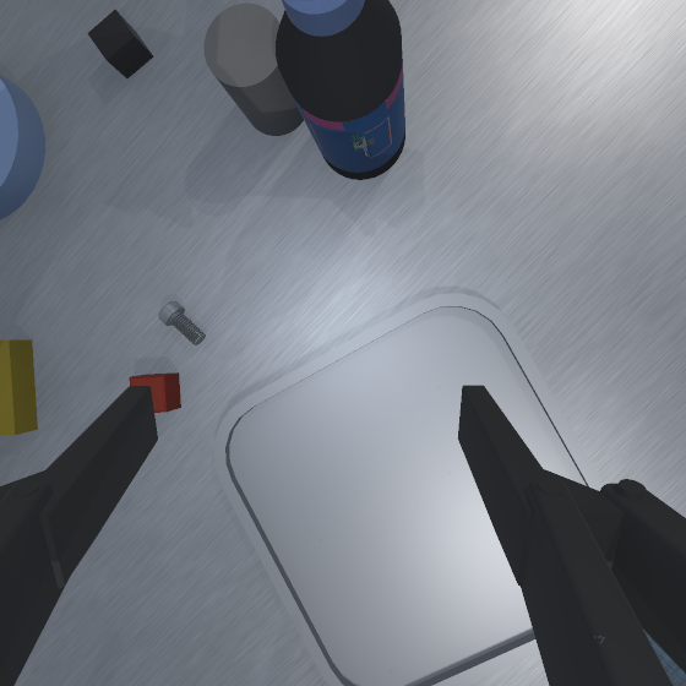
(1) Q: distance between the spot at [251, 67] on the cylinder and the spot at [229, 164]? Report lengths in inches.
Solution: 3.1
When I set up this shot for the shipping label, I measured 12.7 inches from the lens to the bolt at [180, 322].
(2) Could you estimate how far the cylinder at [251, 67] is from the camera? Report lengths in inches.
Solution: 10.2
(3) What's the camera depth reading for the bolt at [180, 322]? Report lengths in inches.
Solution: 12.7
